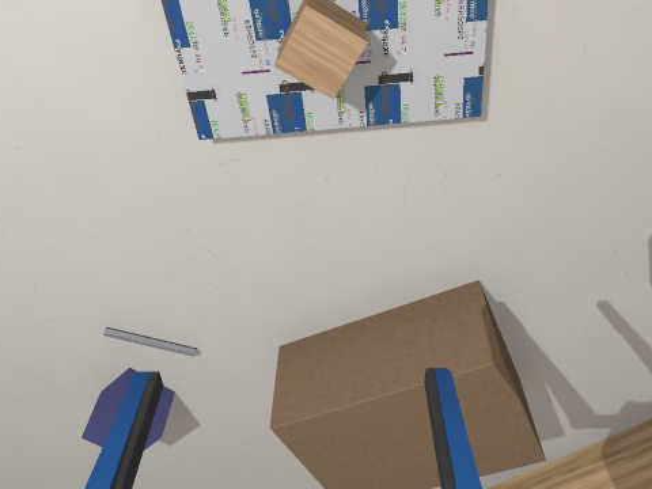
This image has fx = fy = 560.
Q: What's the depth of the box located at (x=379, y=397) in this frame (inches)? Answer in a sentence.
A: That's 16.9 inches.
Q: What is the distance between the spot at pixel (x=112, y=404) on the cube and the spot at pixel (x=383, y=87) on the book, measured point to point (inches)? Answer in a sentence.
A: They're about 14.9 inches apart.
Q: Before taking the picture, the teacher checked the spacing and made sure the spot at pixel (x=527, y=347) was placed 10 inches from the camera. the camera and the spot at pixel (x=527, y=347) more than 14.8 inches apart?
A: no
